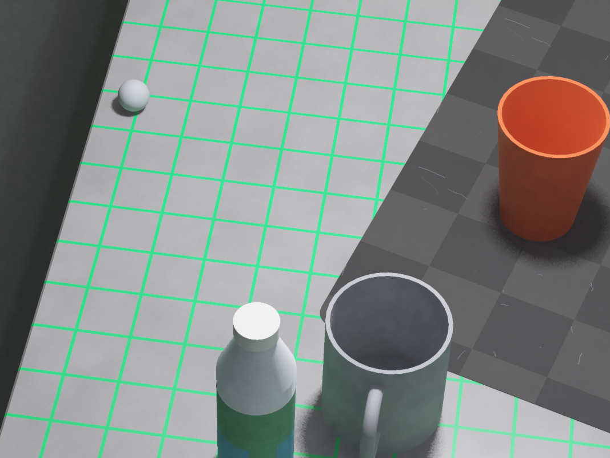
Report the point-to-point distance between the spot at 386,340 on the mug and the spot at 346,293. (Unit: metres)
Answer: 0.08
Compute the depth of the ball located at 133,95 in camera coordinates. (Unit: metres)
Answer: 1.55
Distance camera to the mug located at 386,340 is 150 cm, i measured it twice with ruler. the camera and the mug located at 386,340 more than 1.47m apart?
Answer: yes
